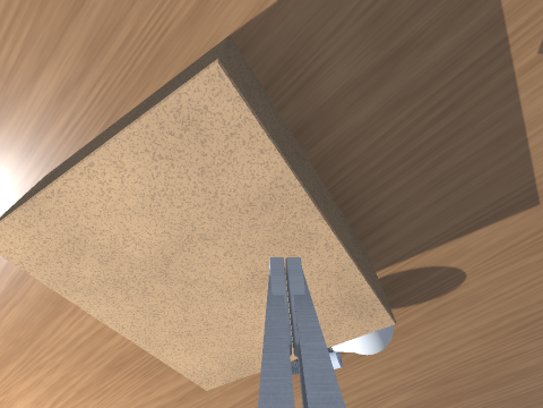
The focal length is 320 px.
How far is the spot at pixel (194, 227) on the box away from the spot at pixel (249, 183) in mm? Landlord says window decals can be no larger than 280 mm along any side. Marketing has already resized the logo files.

36 mm

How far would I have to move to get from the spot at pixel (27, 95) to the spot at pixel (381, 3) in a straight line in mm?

190 mm

